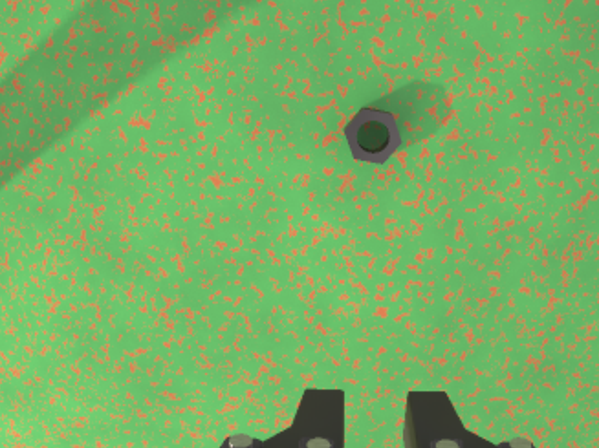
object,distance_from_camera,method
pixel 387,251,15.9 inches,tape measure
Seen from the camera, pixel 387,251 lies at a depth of 15.9 inches.
